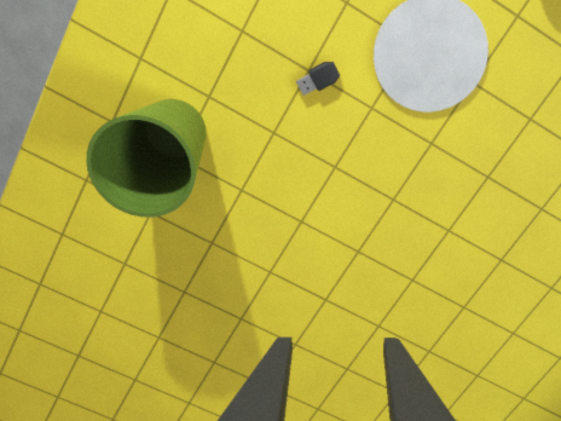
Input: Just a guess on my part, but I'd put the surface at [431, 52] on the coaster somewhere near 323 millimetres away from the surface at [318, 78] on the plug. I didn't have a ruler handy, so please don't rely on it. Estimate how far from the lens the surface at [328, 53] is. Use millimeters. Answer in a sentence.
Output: The surface at [328, 53] sits 457 millimetres from the camera.
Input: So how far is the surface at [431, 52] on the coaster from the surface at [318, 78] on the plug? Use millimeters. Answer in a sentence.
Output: Measured point to point, the surface at [431, 52] on the coaster and the surface at [318, 78] on the plug are 87 millimetres apart.
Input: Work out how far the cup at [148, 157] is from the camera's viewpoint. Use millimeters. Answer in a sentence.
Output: Measured from the camera, the cup at [148, 157] is 480 millimetres away.
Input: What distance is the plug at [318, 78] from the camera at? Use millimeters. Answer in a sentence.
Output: The distance from the camera to the plug at [318, 78] is 456 millimetres.
